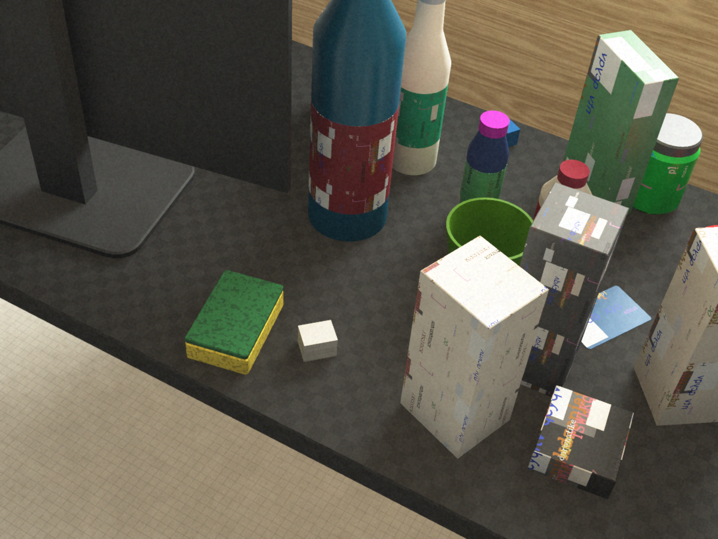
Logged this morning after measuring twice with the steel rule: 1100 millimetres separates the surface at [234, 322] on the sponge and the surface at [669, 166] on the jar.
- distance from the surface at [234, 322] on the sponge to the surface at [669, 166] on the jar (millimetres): 1100
